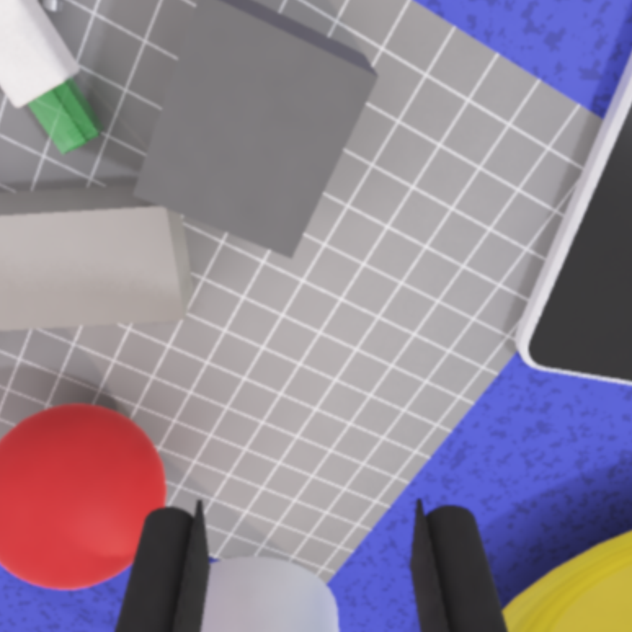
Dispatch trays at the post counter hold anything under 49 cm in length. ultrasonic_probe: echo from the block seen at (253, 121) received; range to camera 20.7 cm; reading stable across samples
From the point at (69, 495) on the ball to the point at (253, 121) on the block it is 15.1 cm.
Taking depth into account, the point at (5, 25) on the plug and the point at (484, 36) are 15.9 cm apart.
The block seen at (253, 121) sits 20.7 cm from the camera.
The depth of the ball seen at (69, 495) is 24.9 cm.
